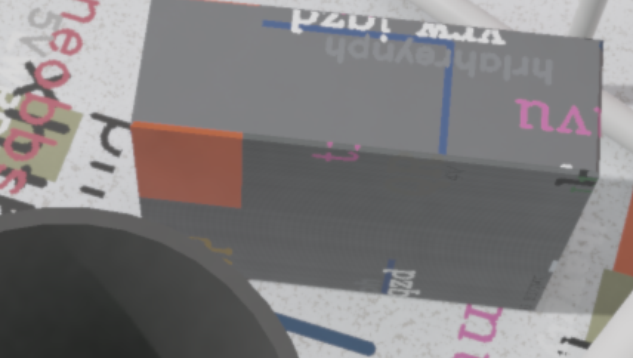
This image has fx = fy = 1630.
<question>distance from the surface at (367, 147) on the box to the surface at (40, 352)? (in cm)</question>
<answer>7.1</answer>
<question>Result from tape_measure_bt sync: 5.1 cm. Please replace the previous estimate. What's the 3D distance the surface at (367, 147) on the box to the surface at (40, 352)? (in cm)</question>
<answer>5.1</answer>
